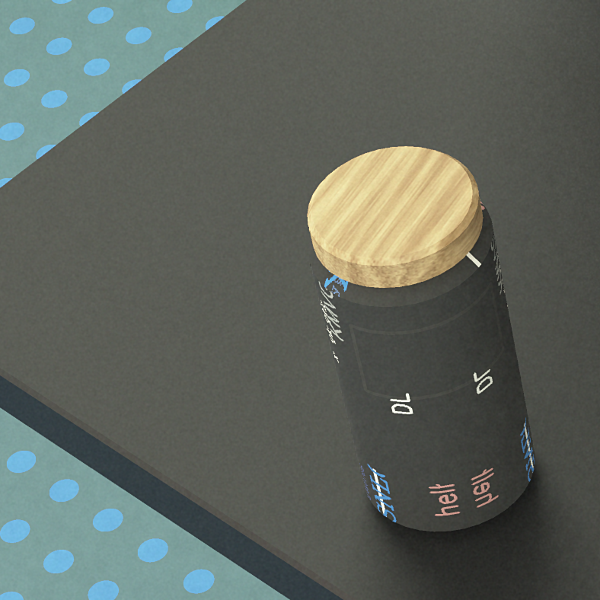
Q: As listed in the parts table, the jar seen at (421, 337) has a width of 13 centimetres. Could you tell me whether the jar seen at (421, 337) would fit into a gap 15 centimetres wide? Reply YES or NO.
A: YES
